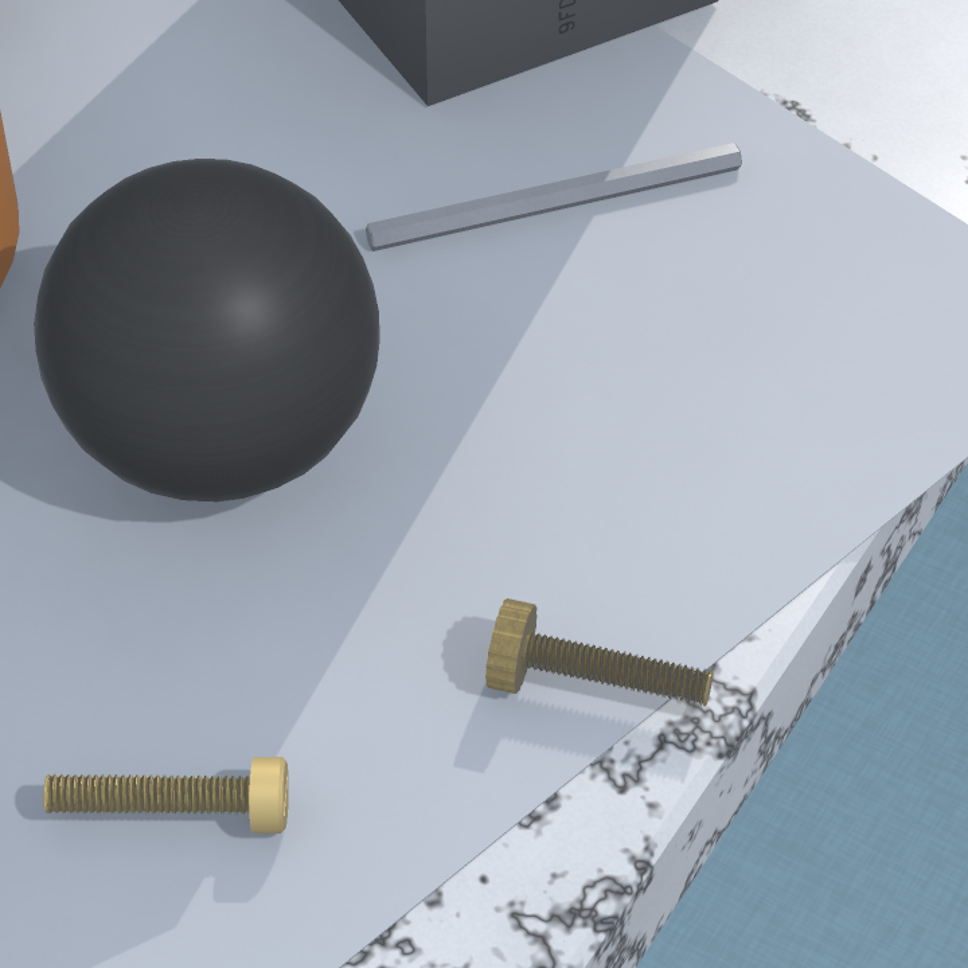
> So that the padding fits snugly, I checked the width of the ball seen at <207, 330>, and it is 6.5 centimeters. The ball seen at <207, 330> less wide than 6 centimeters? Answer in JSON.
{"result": false}
